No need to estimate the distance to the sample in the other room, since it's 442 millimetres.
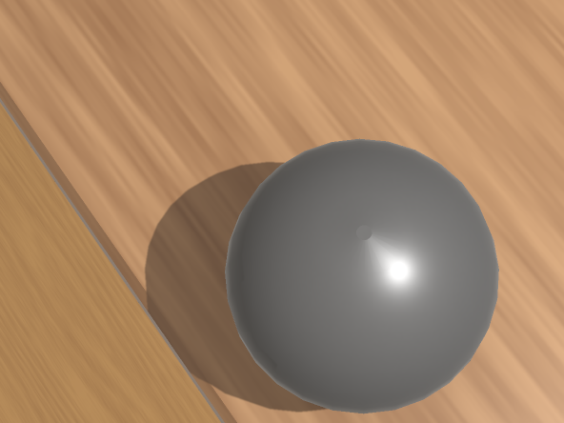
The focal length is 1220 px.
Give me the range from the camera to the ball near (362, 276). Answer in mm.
201
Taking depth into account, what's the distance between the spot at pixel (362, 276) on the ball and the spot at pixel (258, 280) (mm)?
19
